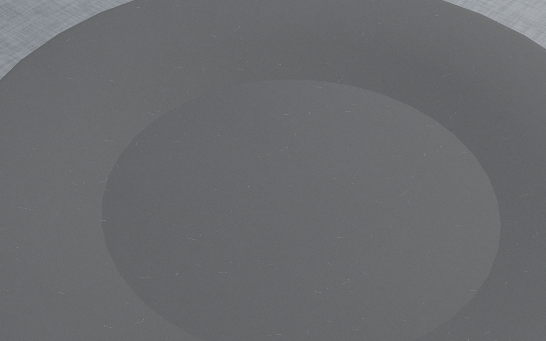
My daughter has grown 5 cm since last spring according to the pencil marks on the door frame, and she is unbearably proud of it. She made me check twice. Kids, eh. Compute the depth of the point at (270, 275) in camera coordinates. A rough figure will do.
About 37 cm
